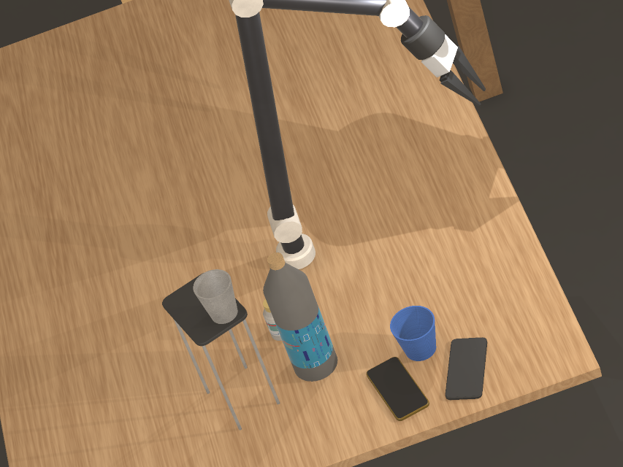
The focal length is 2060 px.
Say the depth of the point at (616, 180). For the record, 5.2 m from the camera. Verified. 5.2 m
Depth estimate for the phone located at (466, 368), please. 3.91 m
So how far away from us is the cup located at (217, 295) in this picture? 3.79 m
